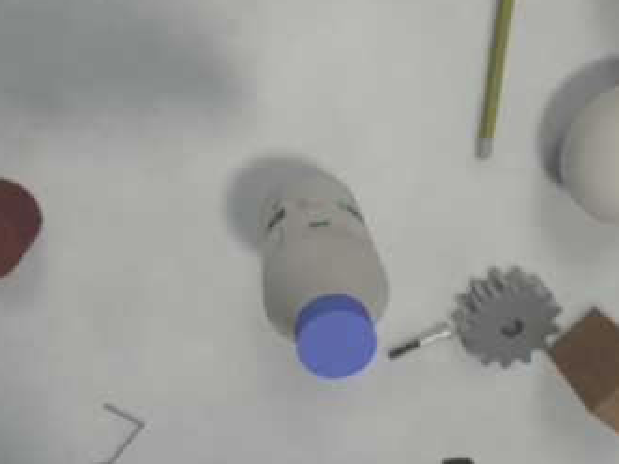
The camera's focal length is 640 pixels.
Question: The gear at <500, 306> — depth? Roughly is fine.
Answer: approximately 14 inches

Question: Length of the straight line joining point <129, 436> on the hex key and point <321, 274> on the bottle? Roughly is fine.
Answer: approximately 9 inches

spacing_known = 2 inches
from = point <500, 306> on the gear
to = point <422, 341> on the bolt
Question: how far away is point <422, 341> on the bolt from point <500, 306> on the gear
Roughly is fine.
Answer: 2 inches

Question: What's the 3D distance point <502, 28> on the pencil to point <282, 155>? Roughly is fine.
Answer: approximately 5 inches

